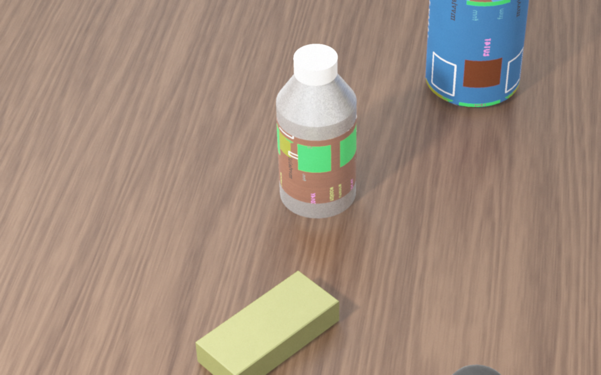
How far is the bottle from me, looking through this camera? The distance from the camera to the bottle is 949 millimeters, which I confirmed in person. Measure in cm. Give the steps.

Distance = 94.9 cm (from the question)
There's nothing to calculate: the depth is 94.9 cm.
